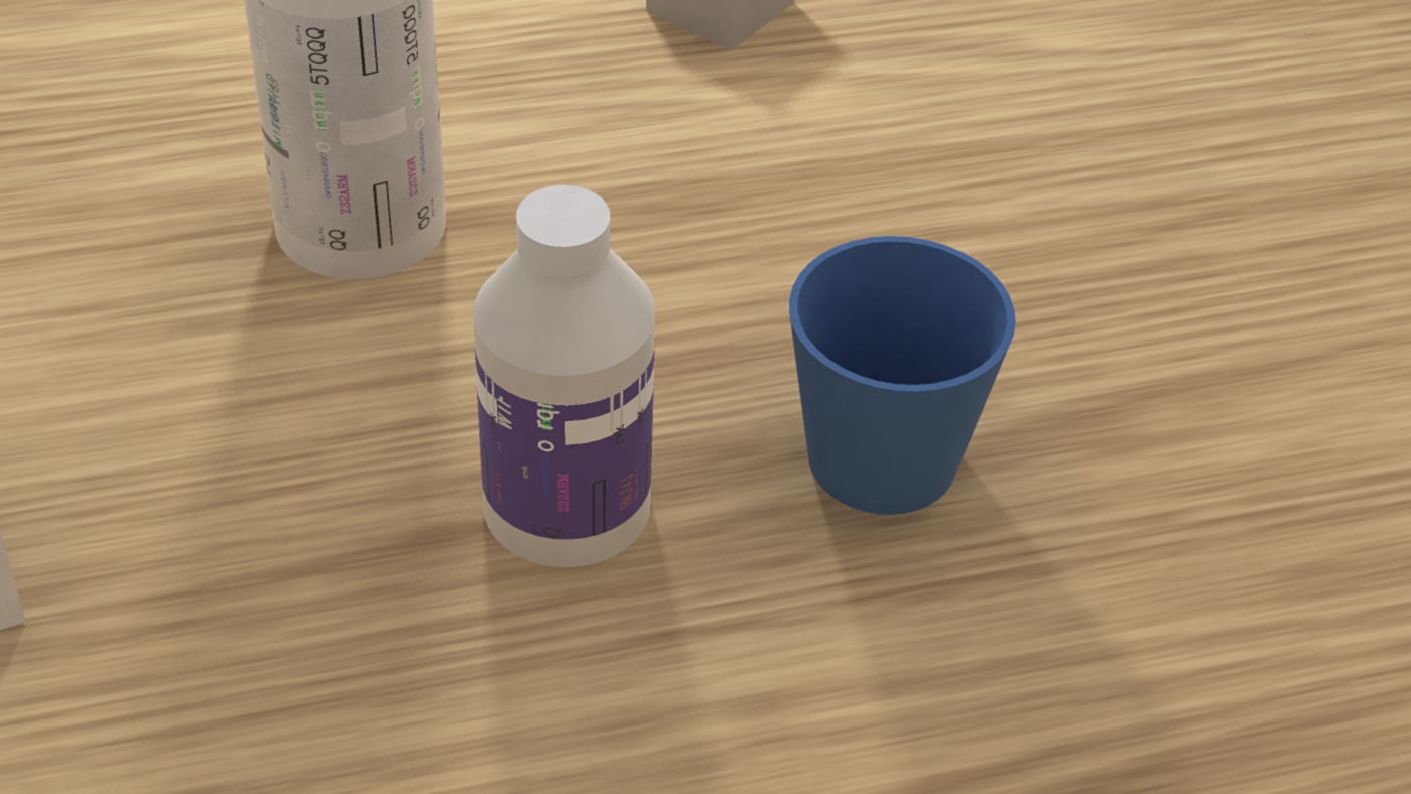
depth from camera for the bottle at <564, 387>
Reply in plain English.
The camera is 73.2 cm from the bottle at <564, 387>.
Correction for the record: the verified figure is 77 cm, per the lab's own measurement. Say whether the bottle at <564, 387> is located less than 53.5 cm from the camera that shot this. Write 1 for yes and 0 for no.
0
